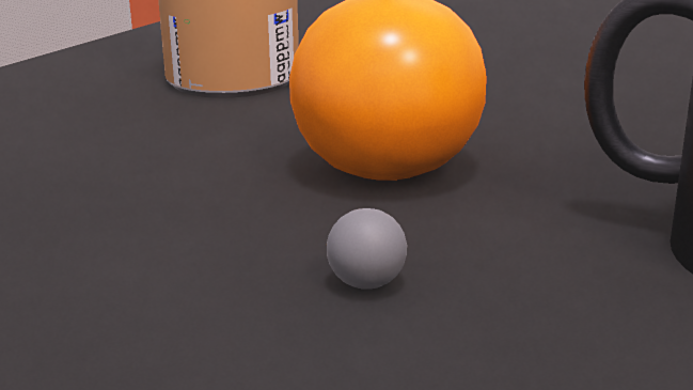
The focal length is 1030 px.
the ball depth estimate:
0.327 metres.
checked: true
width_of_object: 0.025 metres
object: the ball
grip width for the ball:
0.025 metres.
